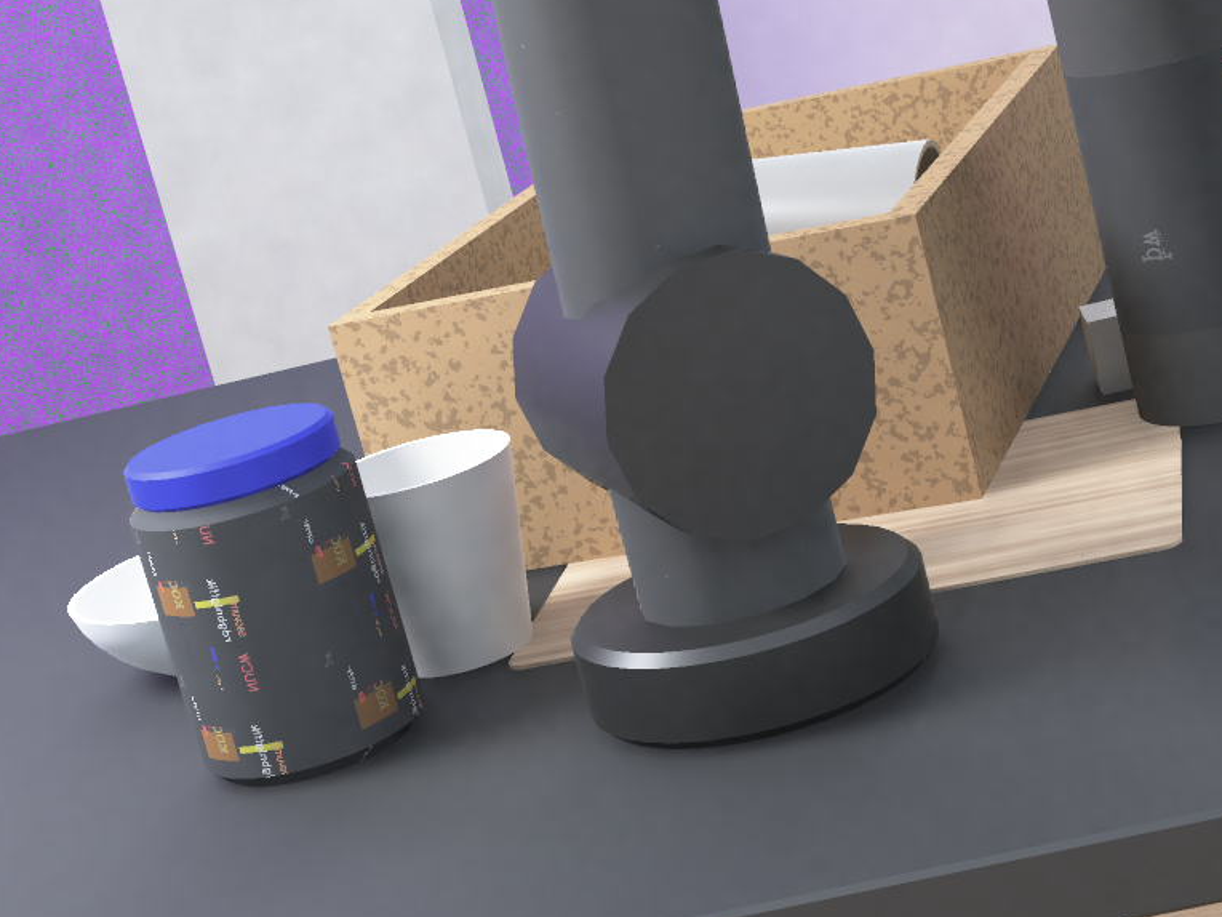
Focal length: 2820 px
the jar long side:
5.3 inches.
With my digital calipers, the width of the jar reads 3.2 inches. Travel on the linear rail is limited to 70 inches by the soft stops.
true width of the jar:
3.2 inches.
